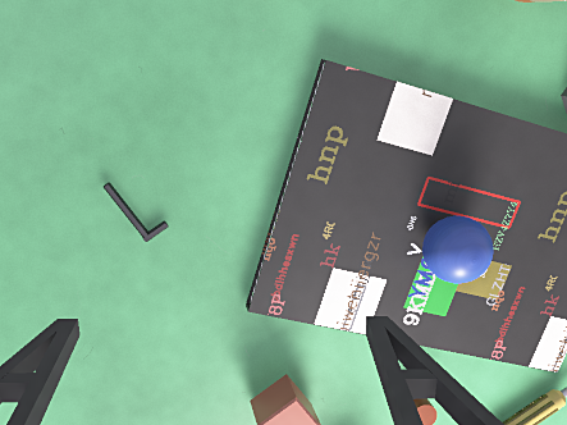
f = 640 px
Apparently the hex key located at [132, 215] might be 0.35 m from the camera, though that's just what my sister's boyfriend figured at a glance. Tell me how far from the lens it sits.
Roughly 0.389 m
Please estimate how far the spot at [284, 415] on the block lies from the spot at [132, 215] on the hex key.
Roughly 0.165 m
